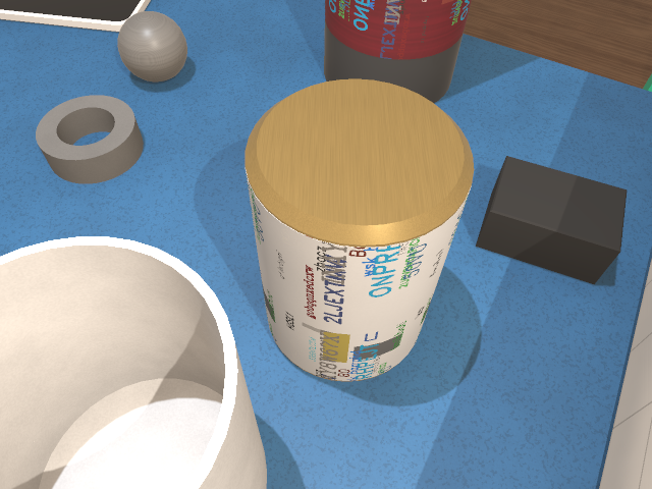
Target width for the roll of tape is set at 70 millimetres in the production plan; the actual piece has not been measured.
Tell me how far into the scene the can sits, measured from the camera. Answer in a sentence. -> Relative to the camera, the can sits at a depth of 153 millimetres.
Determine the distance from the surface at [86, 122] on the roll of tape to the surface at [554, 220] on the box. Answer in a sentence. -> The direct distance between the surface at [86, 122] on the roll of tape and the surface at [554, 220] on the box works out to 269 millimetres.
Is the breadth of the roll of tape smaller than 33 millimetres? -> No.
